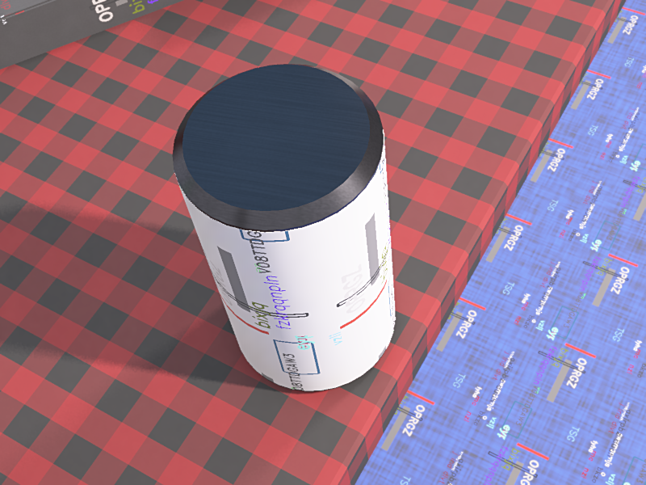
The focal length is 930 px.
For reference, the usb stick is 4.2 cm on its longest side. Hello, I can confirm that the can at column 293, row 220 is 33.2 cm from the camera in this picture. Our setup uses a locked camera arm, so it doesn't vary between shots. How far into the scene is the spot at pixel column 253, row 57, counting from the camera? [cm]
58.4

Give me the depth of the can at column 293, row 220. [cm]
33.2

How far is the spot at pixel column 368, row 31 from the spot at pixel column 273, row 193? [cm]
28.1

